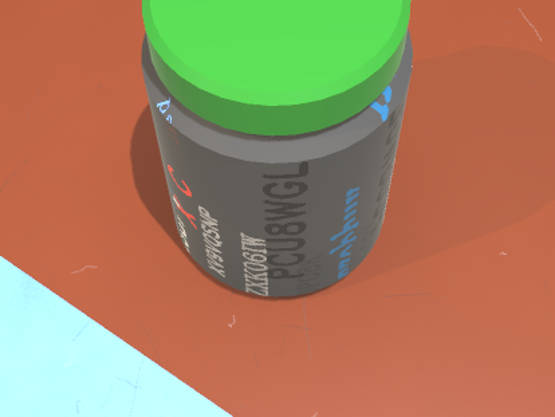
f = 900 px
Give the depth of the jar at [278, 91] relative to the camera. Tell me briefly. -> The jar at [278, 91] sits about 184 millimetres away.
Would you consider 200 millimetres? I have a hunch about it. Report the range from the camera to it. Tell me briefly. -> It's about 184 millimetres away.
